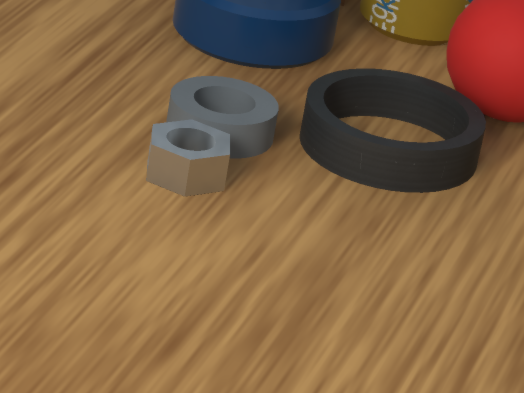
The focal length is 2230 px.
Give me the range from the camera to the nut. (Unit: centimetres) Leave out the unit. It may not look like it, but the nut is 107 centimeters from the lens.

107

